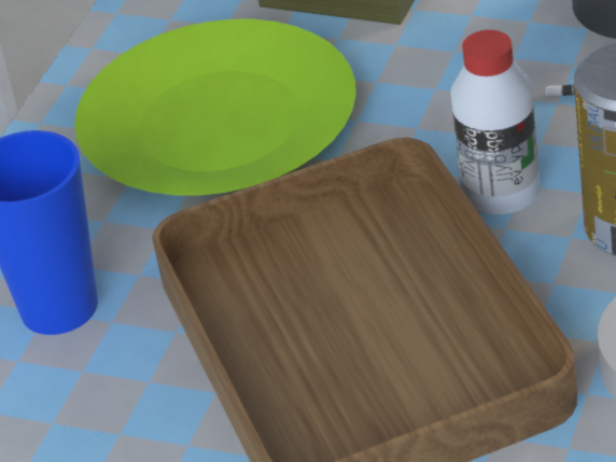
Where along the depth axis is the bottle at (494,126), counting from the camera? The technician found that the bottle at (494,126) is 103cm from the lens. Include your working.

Depth ≈ 103.0 cm (given)
So the depth is 103.0 cm.
